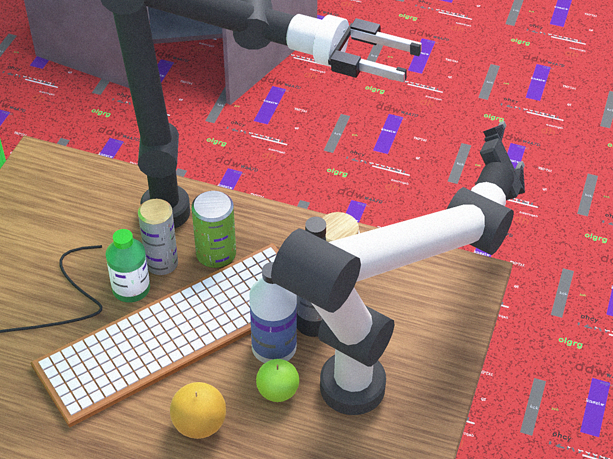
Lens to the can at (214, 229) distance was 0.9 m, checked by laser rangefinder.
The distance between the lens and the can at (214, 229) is 0.9 m.
